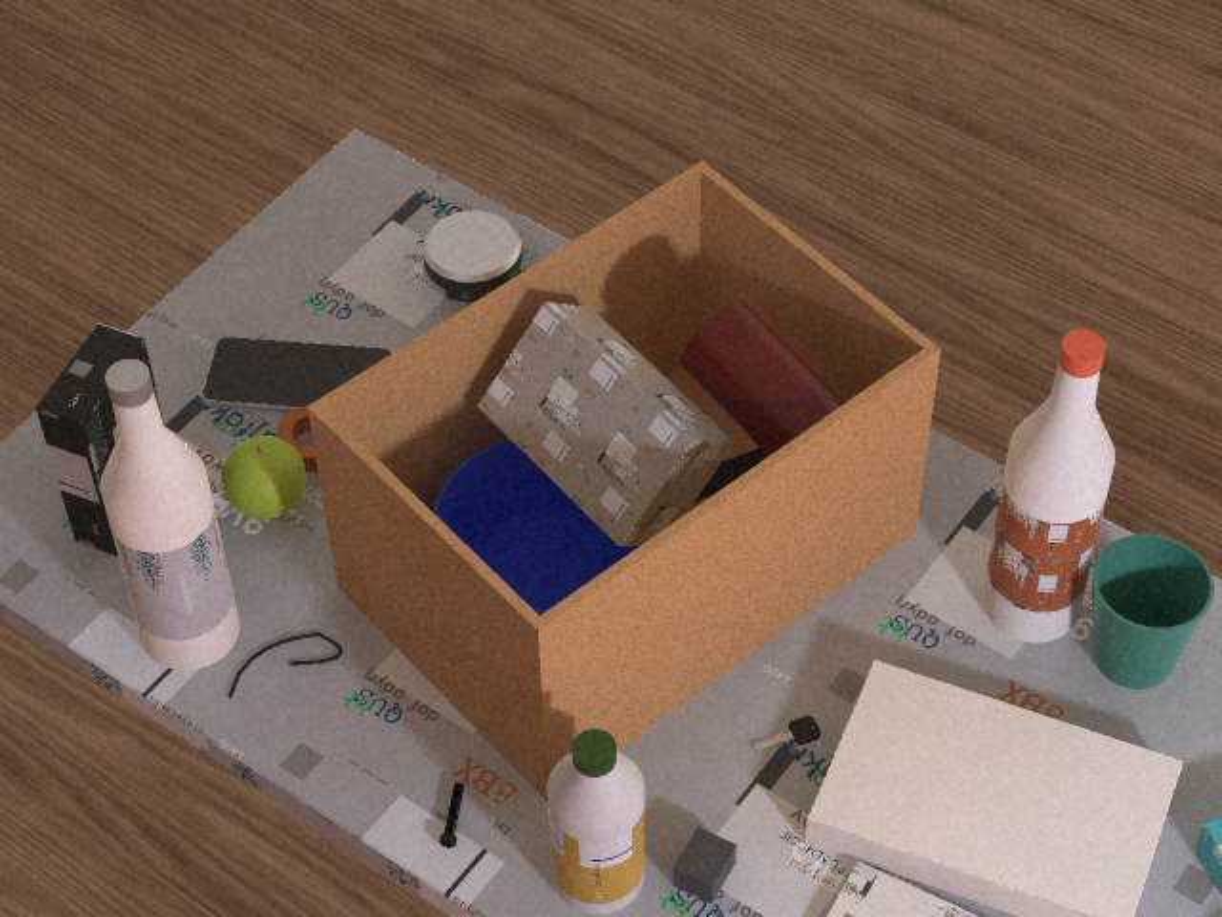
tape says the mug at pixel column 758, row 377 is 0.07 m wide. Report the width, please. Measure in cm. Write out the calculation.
Physical span = 7.0 cm (given)
Answer: 7.0 cm
